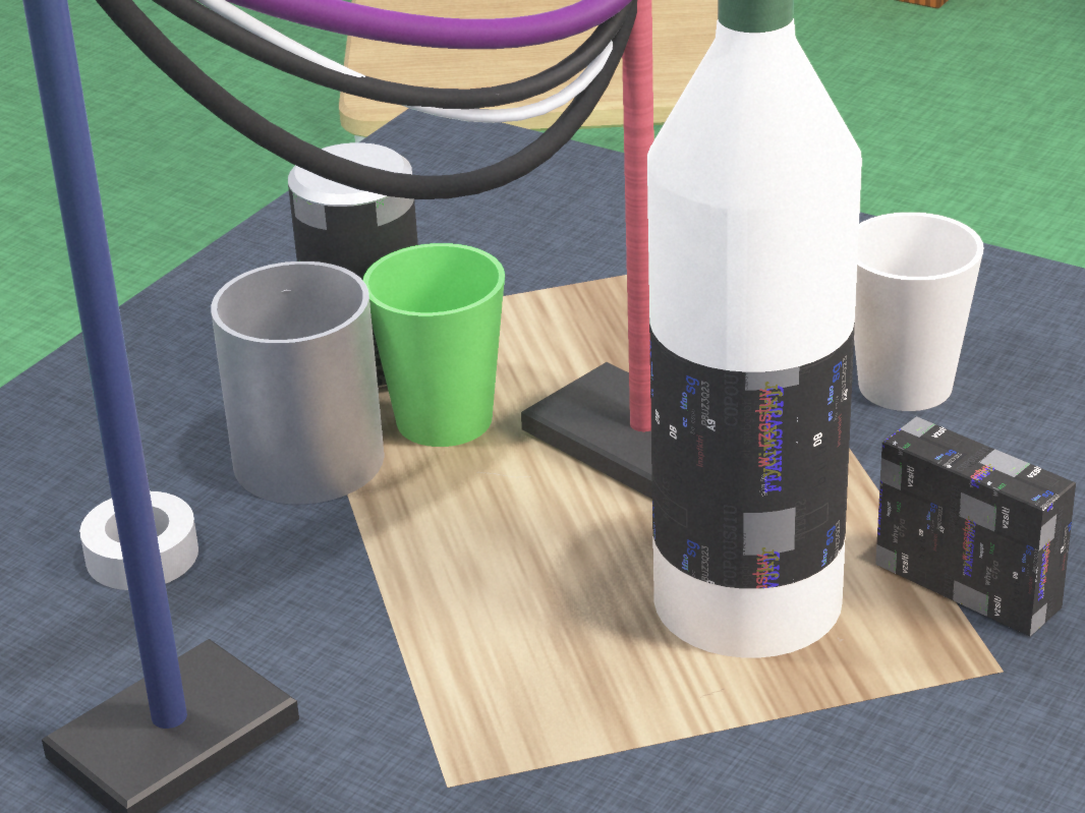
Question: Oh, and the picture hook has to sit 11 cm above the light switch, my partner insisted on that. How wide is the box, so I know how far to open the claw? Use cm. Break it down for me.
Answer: Distance ≈ 103.1 cm
Opposite edges: (879, 487), (1066, 565)
Apparent span = √((1066 - 879)² + (565 - 487)²) = 203 px
Focal length ≈ 2250 px
Physical span = distance × apparent span / focal length = 103.1 × 203 / 2250 = 9.3 cm
